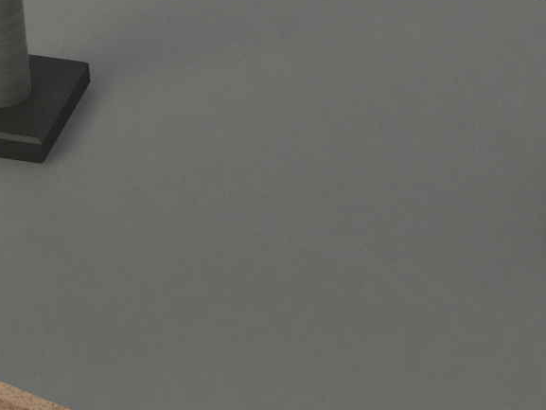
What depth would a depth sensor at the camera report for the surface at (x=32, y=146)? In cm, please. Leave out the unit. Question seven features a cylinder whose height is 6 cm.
140
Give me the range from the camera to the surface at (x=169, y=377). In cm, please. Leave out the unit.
128
